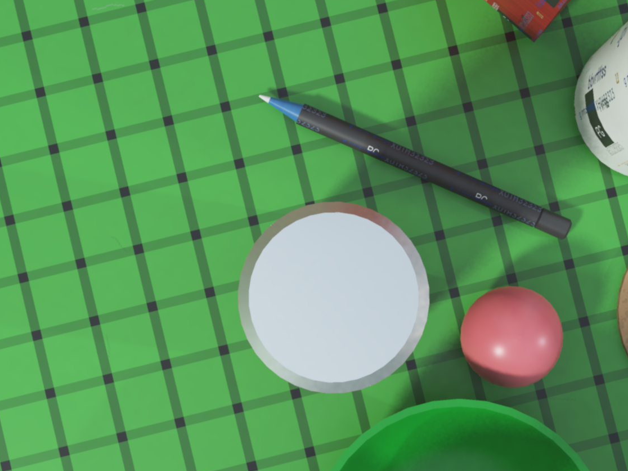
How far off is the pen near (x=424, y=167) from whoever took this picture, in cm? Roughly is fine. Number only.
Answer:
53
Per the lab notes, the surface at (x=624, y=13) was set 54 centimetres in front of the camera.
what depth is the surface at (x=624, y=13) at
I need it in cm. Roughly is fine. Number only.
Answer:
54
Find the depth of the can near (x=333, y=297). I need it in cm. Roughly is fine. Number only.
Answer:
41
